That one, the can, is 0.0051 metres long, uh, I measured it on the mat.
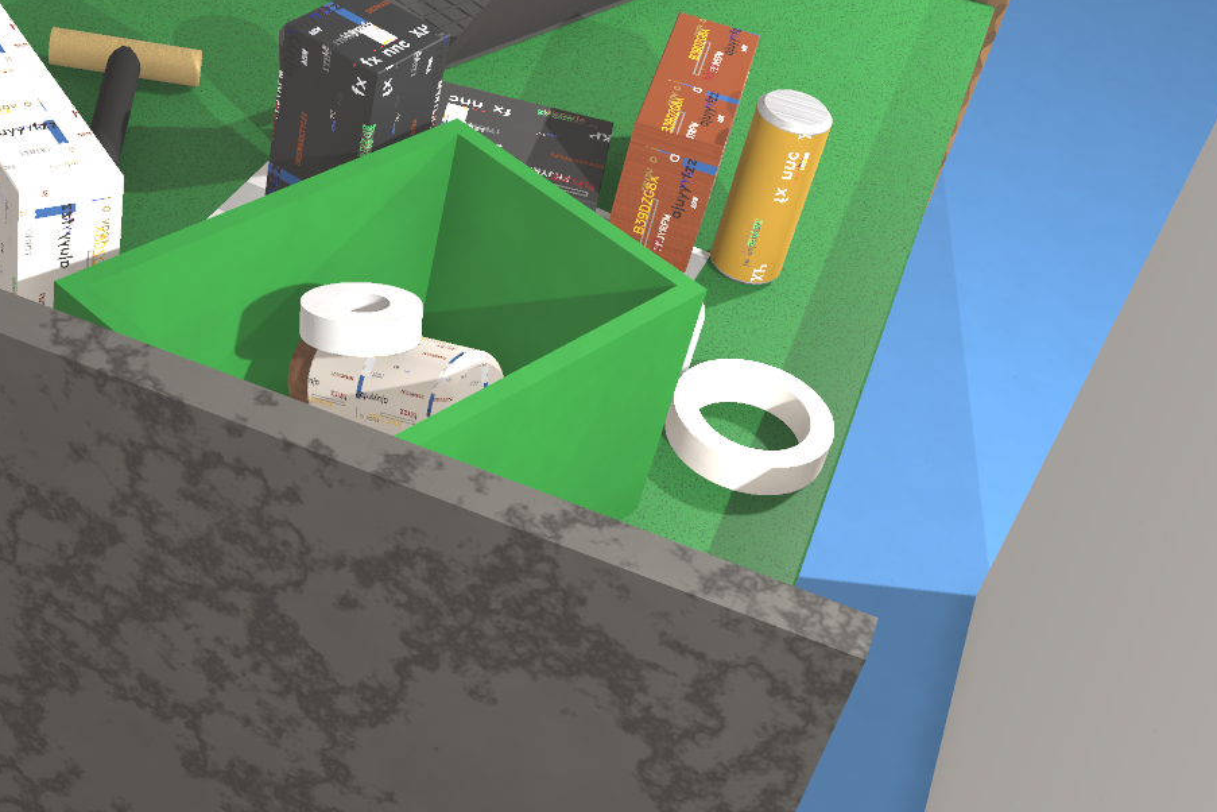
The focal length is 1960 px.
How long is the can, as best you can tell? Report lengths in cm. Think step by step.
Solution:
0.0051 metres can't be right, so I'll go by the picture.
Distance ≈ 137.5 cm
Edges: (738, 280), (801, 92)
Size in pixels = √((801 − 738)² + (280 − 92)²) = 198 px
True size = distance × size in pixels ÷ focal length = 137.5 × 198 ÷ 1960 = 13.9 cm
